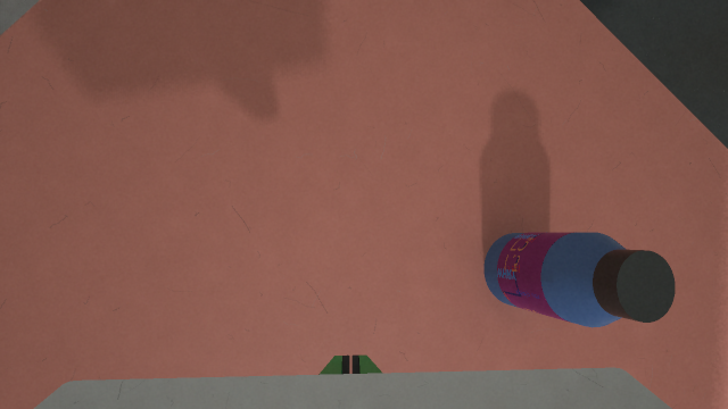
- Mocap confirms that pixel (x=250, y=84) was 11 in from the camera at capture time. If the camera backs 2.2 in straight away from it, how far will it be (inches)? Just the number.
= 13.2
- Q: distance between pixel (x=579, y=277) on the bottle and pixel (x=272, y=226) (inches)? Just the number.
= 7.2
